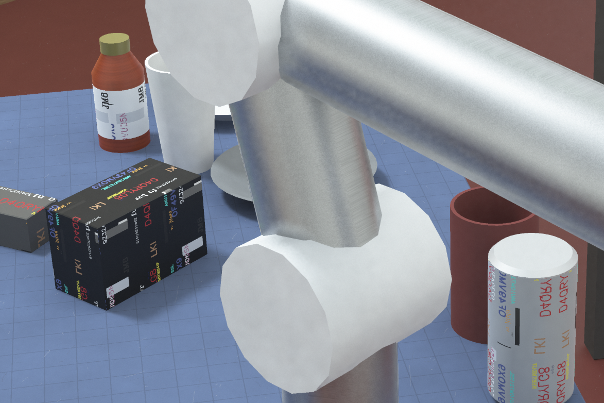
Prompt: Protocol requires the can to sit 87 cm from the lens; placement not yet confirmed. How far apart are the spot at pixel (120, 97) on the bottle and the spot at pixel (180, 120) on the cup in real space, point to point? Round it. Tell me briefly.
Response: Around 9 cm.

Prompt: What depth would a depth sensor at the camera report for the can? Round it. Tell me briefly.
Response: Approximately 120 cm.

